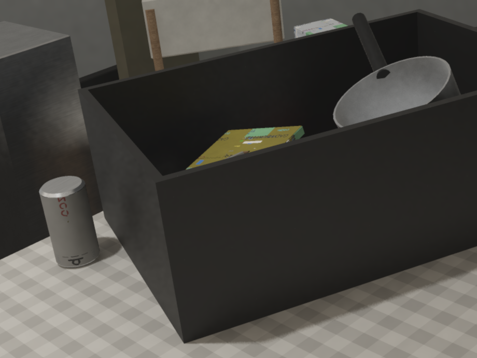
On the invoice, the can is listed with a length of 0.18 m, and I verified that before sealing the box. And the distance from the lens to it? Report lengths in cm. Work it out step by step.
Actual span ~ 18.0 cm (as stated)
Endpoints: (59, 177), (81, 267)
Apparent span = sqrt((81 - 59)**2 + (267 - 177)**2) = 93 px
Focal length ~ 870 px
Depth = focal length * actual span / apparent span = 870 * 18.0 / 93 = 168.4 cm
